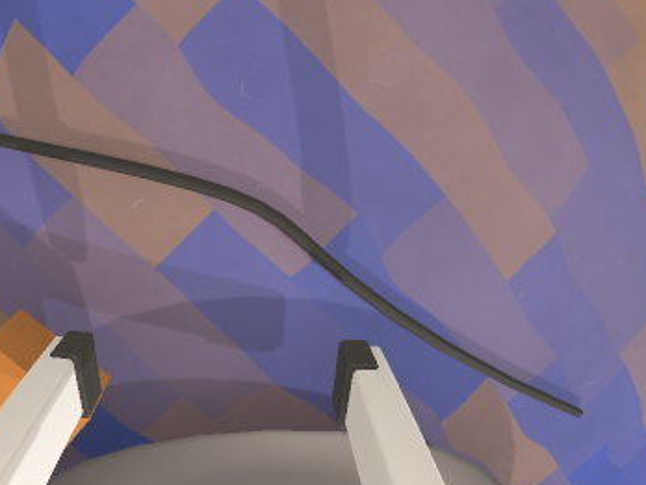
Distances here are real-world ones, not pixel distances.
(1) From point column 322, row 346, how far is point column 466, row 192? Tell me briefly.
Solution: About 7.3cm.
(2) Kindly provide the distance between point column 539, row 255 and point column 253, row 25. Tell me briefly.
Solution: I get 13.1cm.
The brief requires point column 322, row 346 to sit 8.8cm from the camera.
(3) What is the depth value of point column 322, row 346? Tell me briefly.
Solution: Somewhere near 15.6cm.
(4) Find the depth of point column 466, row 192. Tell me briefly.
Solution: Approximately 14.9cm.
